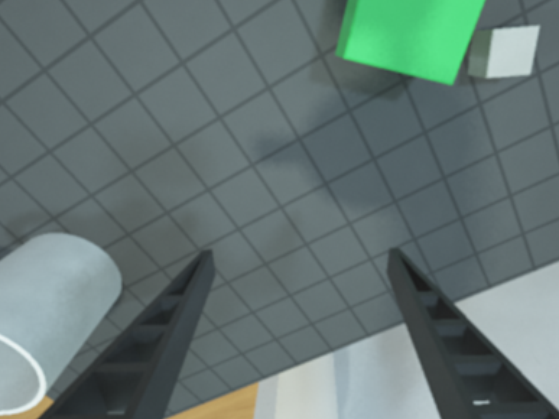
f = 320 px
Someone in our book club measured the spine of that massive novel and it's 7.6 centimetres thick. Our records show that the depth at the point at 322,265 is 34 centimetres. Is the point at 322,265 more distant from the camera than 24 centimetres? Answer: Yes.
